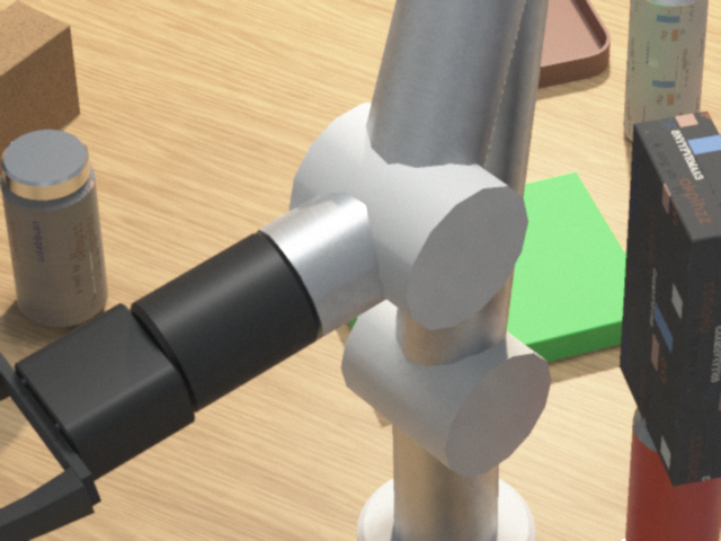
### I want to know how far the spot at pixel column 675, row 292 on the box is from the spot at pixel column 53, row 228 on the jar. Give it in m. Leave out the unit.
0.5

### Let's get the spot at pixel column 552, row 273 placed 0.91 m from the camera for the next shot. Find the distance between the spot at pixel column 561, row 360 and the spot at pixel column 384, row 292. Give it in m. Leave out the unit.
0.46

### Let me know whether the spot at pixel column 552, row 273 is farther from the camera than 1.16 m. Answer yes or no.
yes

